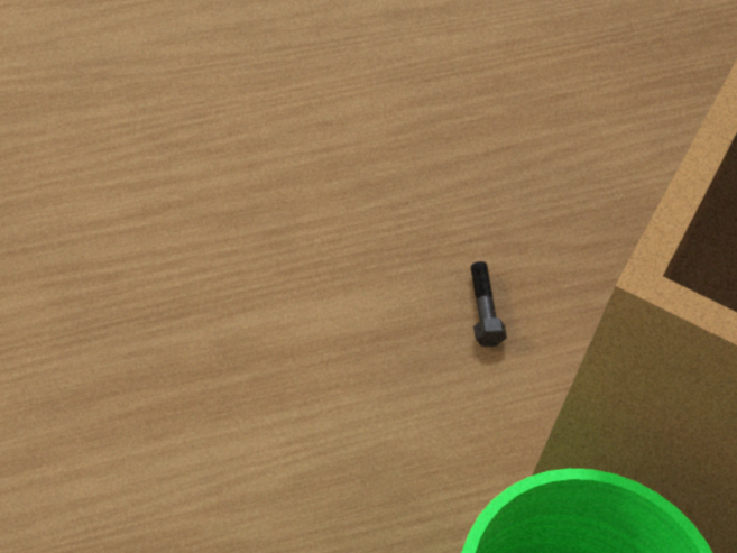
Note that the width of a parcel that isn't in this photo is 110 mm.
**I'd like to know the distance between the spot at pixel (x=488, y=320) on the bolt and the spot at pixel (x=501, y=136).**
about 88 mm

